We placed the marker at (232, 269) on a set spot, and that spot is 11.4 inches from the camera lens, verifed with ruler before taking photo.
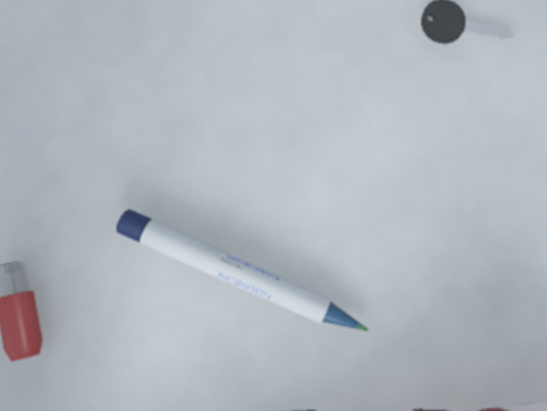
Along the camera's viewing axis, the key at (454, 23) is 12.1 inches out.
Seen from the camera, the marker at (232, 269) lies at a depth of 11.4 inches.
